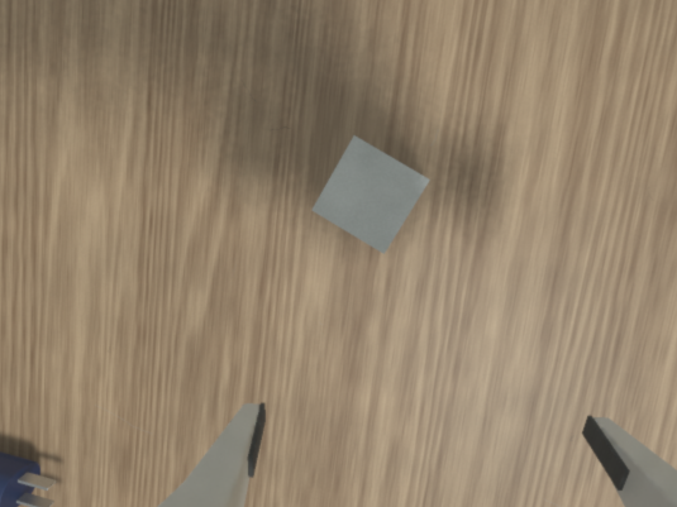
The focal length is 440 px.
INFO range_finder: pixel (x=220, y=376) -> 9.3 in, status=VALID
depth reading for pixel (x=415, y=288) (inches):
8.3
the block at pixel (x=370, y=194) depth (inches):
6.8
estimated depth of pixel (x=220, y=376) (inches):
9.3
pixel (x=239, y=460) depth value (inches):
3.5
